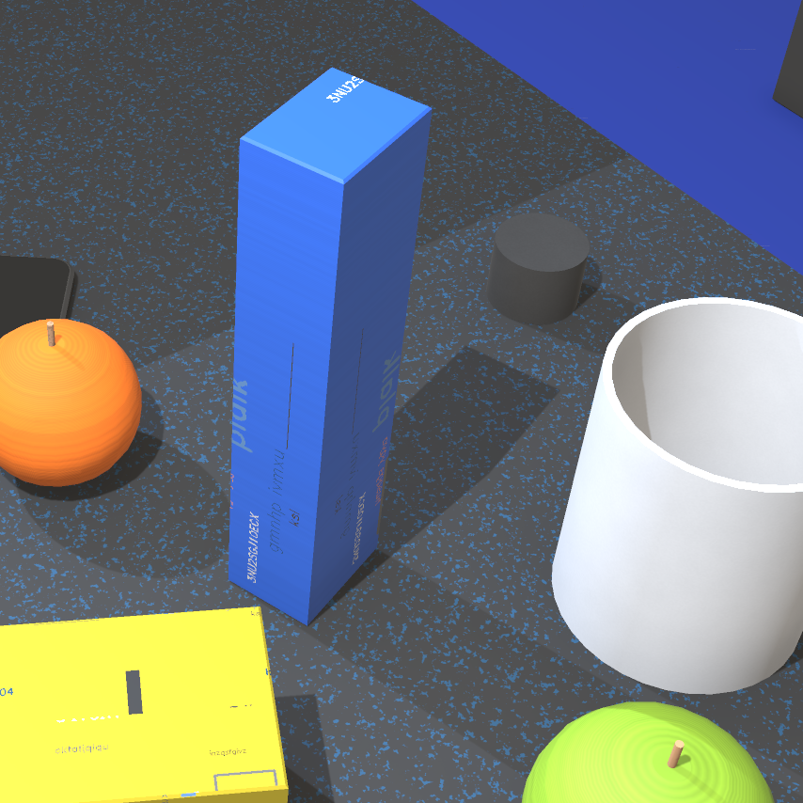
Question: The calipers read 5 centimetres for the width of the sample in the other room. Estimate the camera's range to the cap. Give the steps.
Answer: Actual span ~ 3.9 cm
Edge pixels: (490, 260), (582, 276)
Span in pixels = sqrt((582 - 490)**2 + (276 - 260)**2) = 93 px
Focal length ~ 1590 px
Depth = focal length * actual span / span in pixels = 1590 * 3.9 / 93 = 66.7 cm
